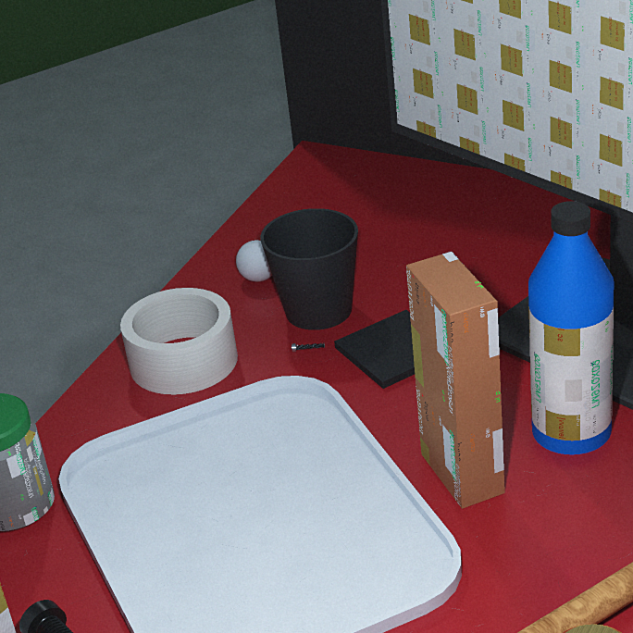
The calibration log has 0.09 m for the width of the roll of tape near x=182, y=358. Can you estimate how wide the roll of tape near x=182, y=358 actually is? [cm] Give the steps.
Physical size = 9.0 cm (given)
There's nothing to calculate: the width is 9.0 cm.
